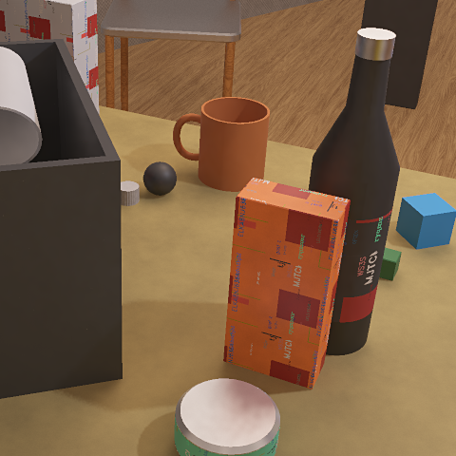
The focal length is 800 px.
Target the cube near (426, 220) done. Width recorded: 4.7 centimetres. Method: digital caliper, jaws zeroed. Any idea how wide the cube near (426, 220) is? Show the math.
Physical span ≈ 4.7 cm (as stated)
Answer: 4.7 cm
